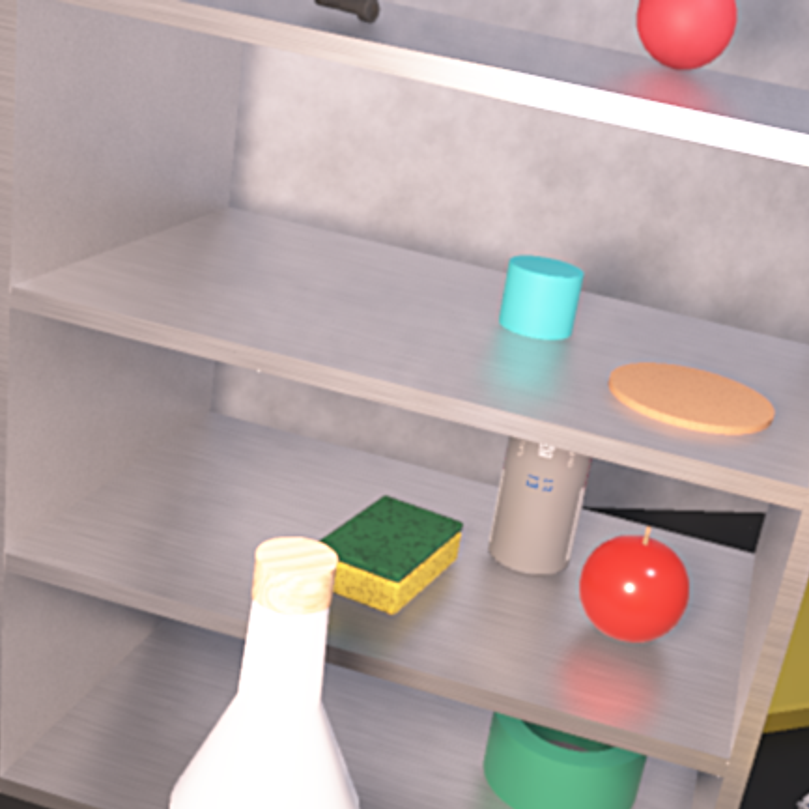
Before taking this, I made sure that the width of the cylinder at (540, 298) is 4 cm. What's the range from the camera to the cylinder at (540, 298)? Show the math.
Real size: about 4.0 cm, as given
Edges: (505, 290), (576, 304)
Apparent size = sqrt((576 - 505)^2 + (304 - 290)^2) = 72 px
Focal length: about 1250 px
Distance = focal length * real size / apparent size = 1250 * 4.0 / 72 = 69.4 cm
